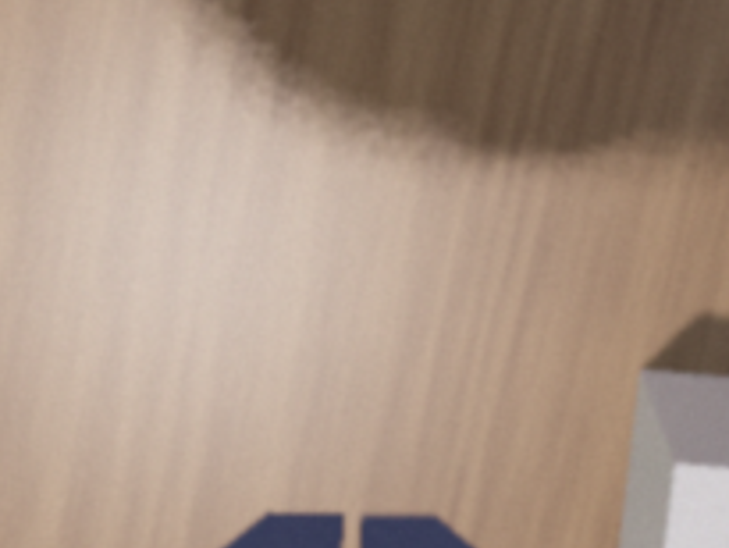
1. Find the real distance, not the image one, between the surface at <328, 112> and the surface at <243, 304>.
Around 1 inch.
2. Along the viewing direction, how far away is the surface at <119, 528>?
Around 8.9 inches.
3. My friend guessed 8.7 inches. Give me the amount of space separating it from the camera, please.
Around 8.9 inches.
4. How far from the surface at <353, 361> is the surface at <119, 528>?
Around 1.4 inches.
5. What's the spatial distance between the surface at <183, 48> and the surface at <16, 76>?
Around 0.8 inches.
